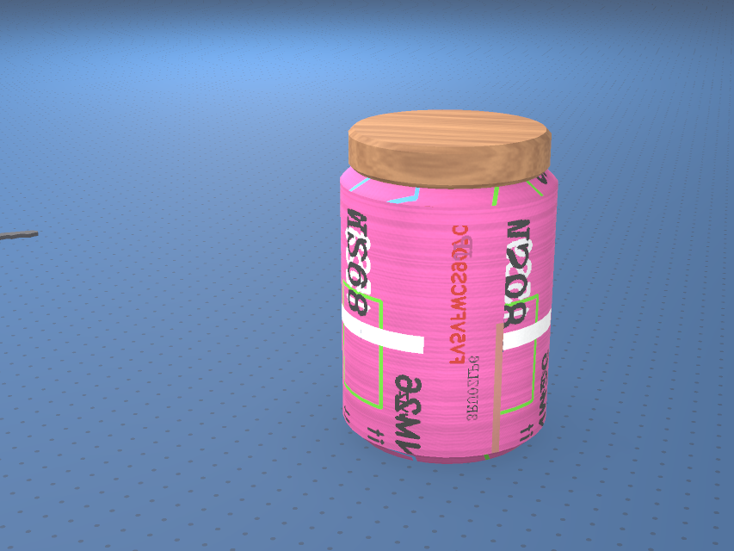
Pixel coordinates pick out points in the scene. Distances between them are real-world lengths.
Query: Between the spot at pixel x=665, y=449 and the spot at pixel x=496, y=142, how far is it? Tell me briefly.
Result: I'd say 0.141 meters.
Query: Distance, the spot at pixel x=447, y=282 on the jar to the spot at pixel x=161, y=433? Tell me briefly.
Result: Close to 0.138 meters.
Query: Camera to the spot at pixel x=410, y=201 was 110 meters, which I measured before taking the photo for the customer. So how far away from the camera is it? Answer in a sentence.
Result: About 0.38 meters, going by the photo. Is 110 meters a typo?
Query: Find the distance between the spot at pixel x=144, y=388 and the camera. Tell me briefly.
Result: 0.481 meters, roughly.
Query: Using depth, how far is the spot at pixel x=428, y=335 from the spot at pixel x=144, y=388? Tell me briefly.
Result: I get 0.151 meters.
